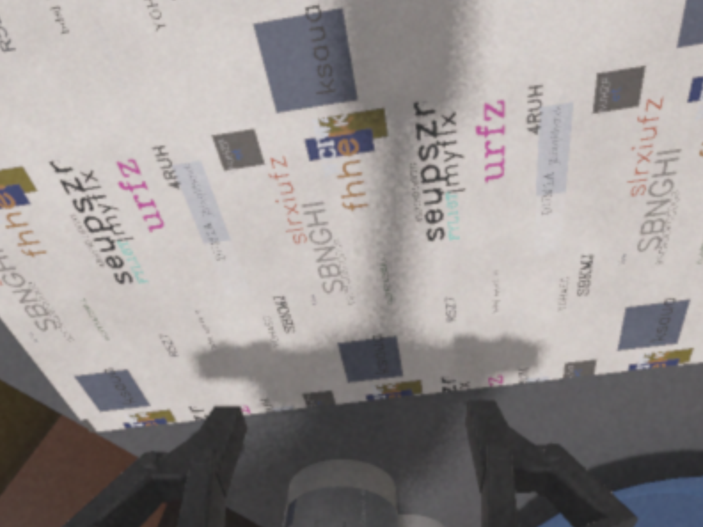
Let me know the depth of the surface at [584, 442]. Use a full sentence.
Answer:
Measured from the camera, the surface at [584, 442] is 212 millimetres away.
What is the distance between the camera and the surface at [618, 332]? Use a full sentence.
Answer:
In camera coordinates, the surface at [618, 332] has a depth of 174 millimetres.
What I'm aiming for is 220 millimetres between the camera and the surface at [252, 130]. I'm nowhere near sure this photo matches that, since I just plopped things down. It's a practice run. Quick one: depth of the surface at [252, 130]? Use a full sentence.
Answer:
Relative to the camera, the surface at [252, 130] sits at a depth of 136 millimetres.
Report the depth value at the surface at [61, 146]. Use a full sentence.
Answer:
The depth at the surface at [61, 146] is 142 millimetres.
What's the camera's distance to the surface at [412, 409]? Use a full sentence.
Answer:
Relative to the camera, the surface at [412, 409] sits at a depth of 202 millimetres.
